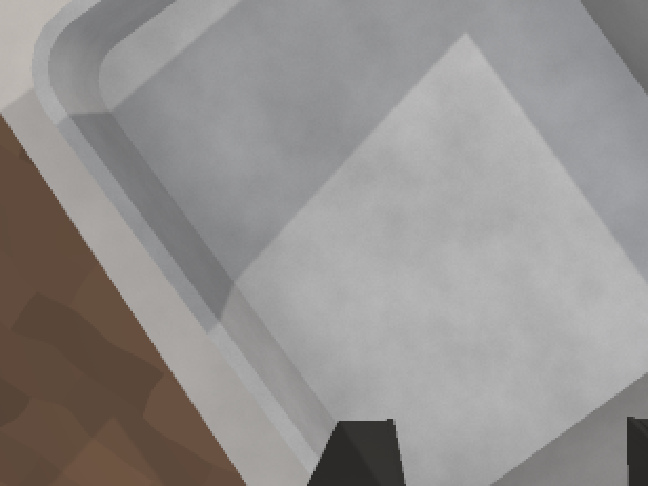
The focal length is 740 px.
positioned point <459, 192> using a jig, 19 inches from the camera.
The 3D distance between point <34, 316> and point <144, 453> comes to 4.5 inches.
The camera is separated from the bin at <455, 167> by 18.9 inches.
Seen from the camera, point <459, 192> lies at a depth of 19 inches.
